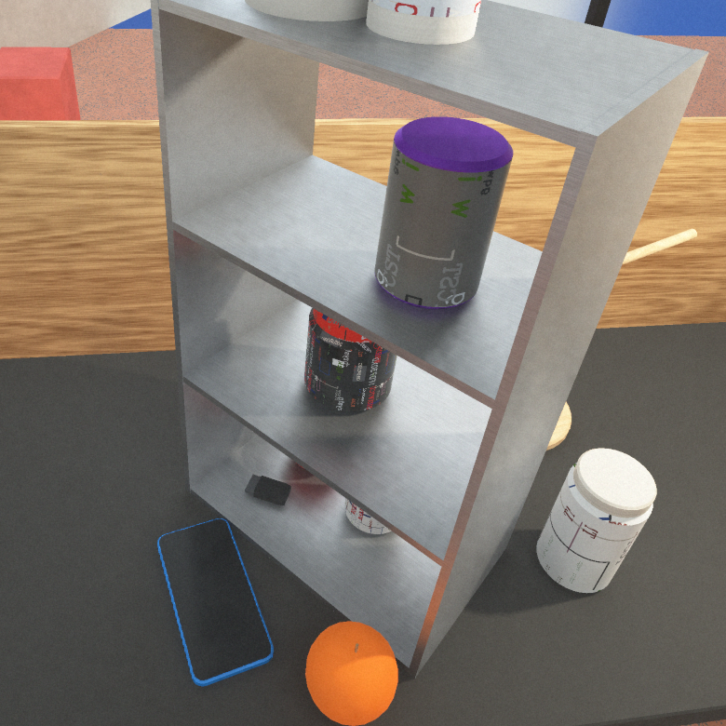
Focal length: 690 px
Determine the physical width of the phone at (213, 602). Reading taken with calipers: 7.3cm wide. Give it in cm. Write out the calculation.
Physical size = 7.3 cm (as stated)
So the width is 7.3 cm.
